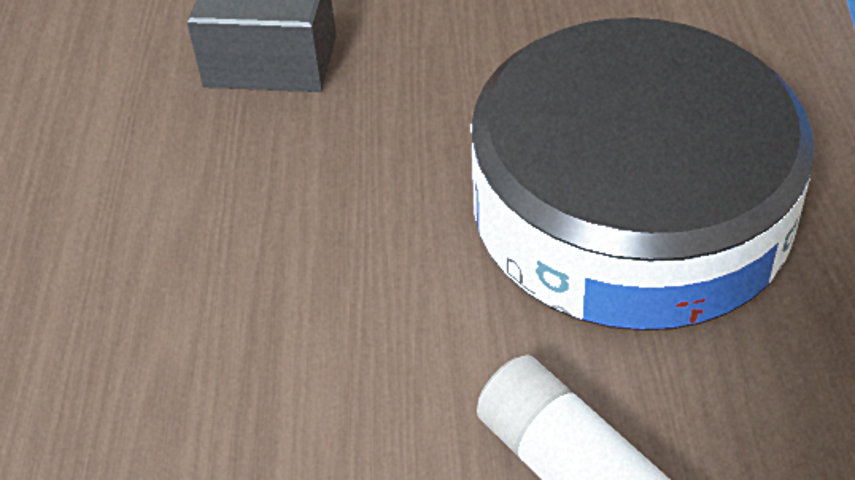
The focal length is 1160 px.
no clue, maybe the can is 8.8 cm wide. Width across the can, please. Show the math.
Depth: about 27.8 cm
Endpoints: (474, 174), (809, 174)
Apparent span = 809 - 474 = 335 px
Actual span = depth * apparent span / focal length = 27.8 * 335 / 1160 = 8.0 cm
